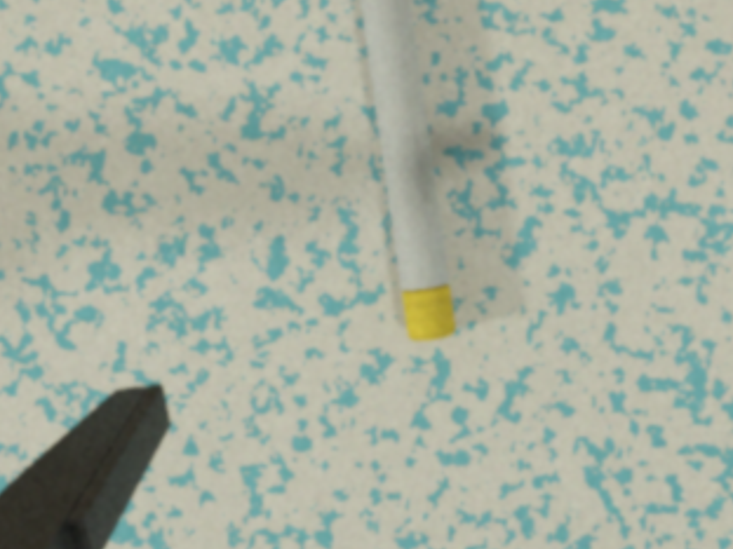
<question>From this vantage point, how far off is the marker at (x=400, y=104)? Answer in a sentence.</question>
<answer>It's roughly 223 millimetres from the lens.</answer>
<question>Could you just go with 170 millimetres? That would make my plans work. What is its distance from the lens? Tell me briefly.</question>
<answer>223 millimetres.</answer>
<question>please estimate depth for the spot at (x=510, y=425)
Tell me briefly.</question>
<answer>Close to 241 millimetres.</answer>
